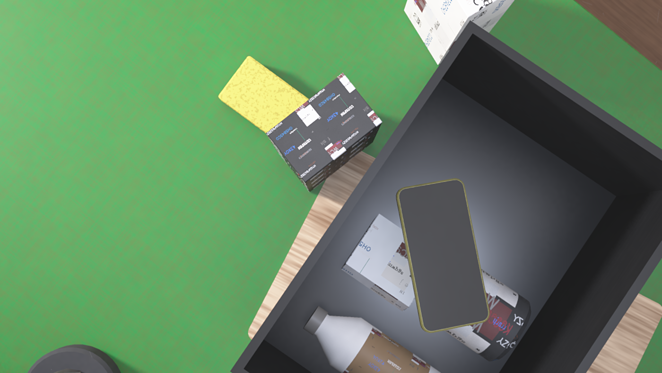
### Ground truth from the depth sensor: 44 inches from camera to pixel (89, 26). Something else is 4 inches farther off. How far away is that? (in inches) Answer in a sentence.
Going by the figure you gave, it's 48 inches.

